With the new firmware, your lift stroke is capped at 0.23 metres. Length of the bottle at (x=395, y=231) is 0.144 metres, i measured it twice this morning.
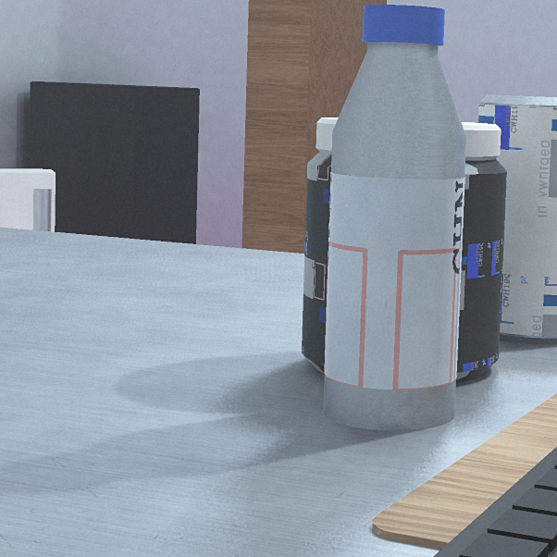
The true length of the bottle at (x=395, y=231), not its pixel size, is 0.144 metres.
